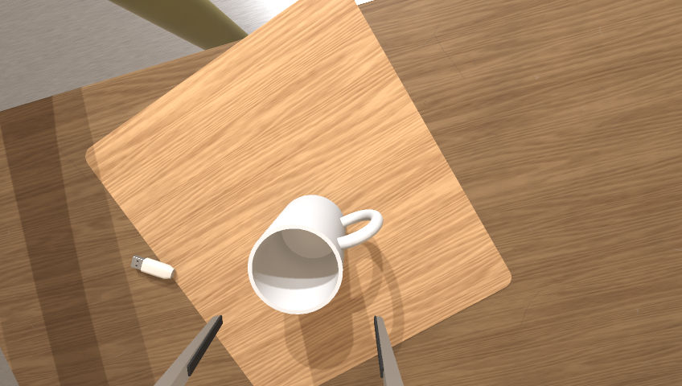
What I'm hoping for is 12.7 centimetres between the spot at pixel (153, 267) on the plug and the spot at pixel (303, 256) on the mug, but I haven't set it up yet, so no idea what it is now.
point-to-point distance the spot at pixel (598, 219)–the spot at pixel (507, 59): 18 centimetres
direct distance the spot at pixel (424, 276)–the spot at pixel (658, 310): 24.2 centimetres
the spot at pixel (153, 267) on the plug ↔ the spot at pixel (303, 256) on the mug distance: 15.4 centimetres
